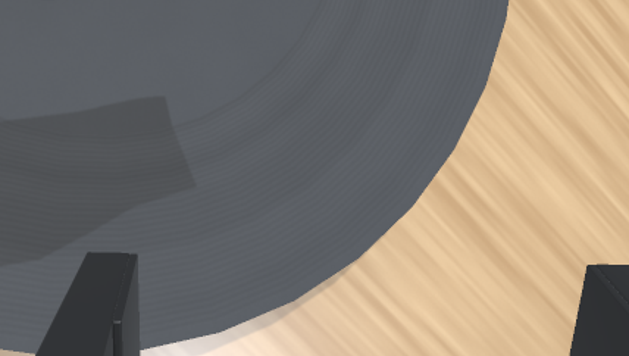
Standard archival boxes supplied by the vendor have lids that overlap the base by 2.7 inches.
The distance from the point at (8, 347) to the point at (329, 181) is 3.9 inches.
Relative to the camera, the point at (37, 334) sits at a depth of 7.3 inches.
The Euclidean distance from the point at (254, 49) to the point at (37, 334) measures 4 inches.
